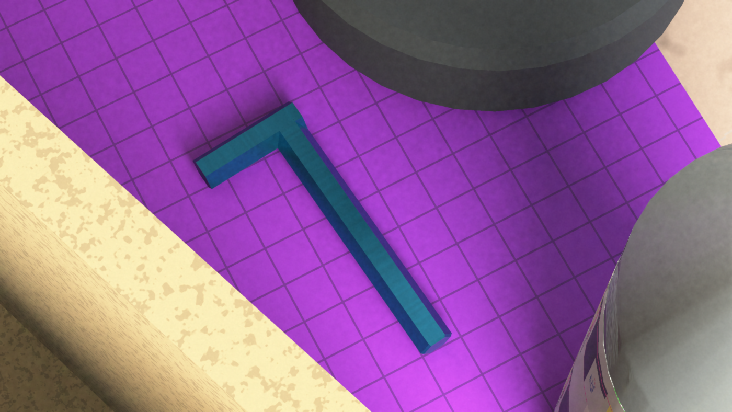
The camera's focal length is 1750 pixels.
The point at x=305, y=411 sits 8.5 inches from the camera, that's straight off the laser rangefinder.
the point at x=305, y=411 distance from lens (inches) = 8.5
